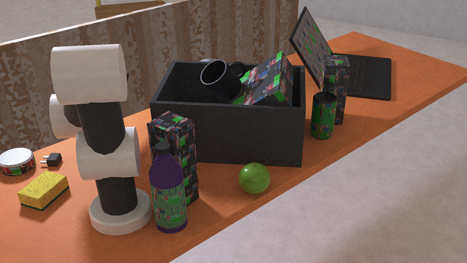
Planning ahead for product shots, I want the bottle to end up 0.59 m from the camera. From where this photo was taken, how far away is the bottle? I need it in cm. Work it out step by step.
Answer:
Actual span ≈ 6.8 cm
Endpoints: (150, 189), (184, 185)
Span in pixels = √((184 − 150)² + (189 − 185)²) = 34 px
Focal length ≈ 480 px
Distance from the camera = focal length × actual span ÷ span in pixels = 480 × 6.8 ÷ 34 = 96.0 cm
